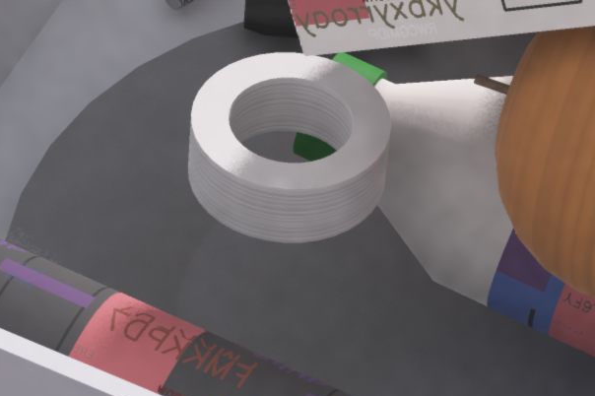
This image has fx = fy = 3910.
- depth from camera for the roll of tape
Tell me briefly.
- The z-distance from the camera to the roll of tape is 981 mm.
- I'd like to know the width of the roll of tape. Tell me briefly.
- For the roll of tape, the width is 50 mm.
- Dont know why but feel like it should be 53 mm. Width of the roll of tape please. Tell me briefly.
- In reality, the roll of tape is 50 mm wide.
